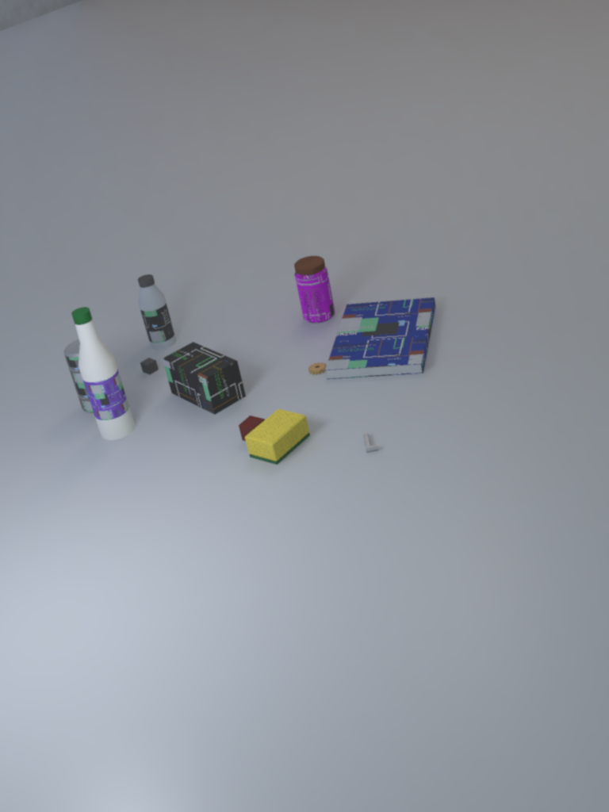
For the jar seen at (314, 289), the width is 0.06 metres.
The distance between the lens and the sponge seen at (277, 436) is 1.74 metres.
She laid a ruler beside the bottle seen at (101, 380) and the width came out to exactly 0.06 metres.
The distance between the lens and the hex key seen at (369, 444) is 1.79 metres.
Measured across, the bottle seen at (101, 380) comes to 0.06 metres.
